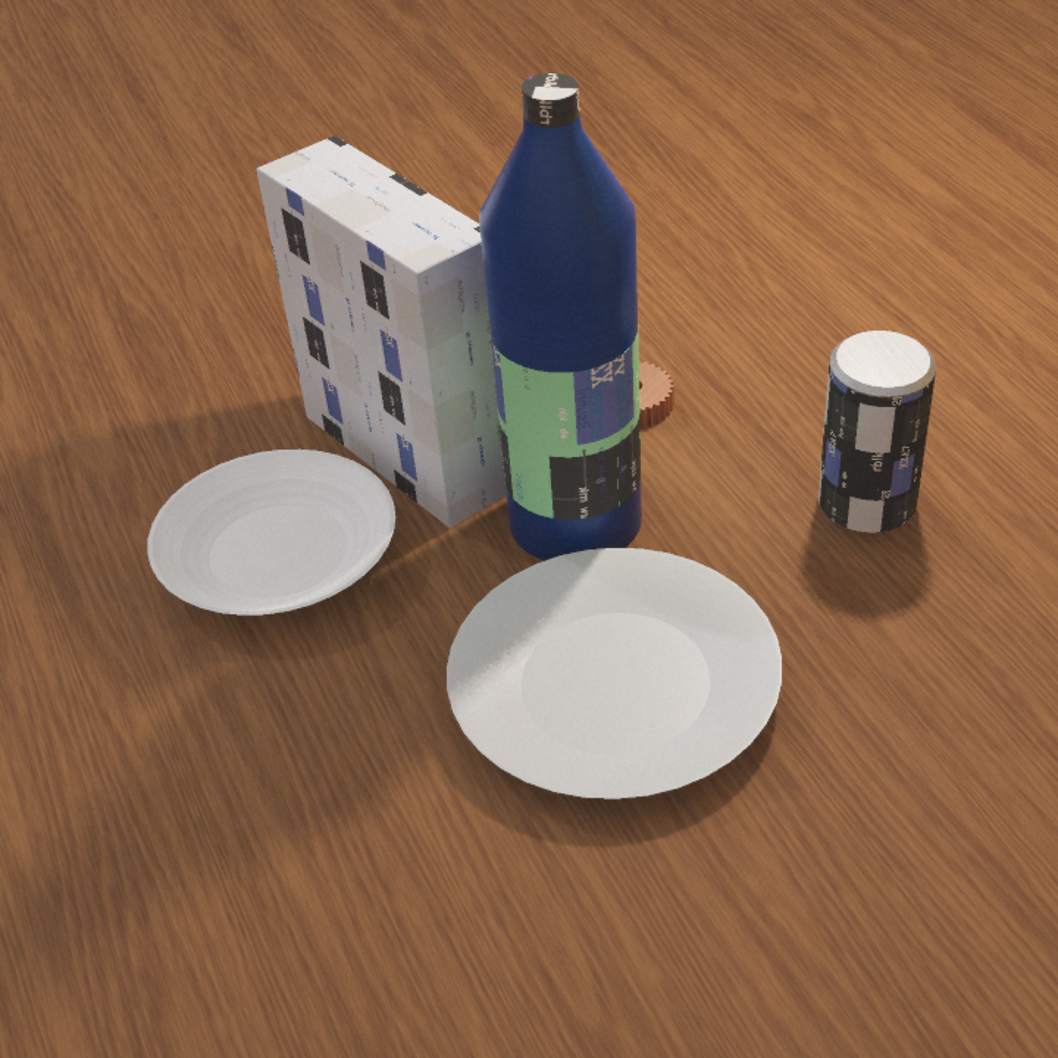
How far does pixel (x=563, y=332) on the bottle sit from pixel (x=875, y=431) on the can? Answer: 210 millimeters
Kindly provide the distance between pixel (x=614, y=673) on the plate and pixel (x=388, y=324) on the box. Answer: 252 millimeters
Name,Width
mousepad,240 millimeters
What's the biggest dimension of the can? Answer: 132 millimeters
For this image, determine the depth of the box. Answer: 955 millimeters
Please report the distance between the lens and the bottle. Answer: 887 millimeters
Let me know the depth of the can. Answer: 973 millimeters
